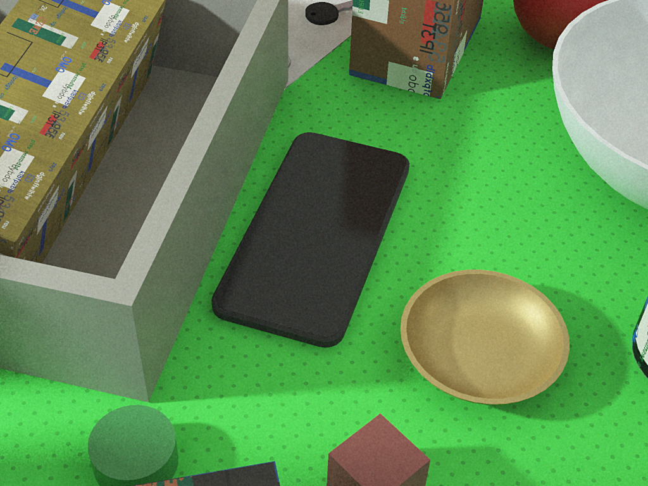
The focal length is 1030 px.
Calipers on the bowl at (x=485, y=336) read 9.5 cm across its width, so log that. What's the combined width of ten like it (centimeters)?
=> 95 cm.
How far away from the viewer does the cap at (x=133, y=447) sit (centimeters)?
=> 53 cm.
